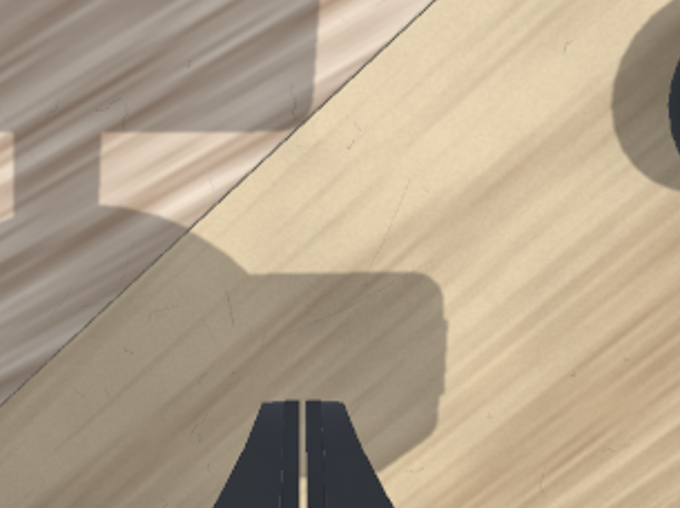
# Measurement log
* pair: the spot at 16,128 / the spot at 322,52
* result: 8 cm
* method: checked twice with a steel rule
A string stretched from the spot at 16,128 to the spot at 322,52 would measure 8 cm.
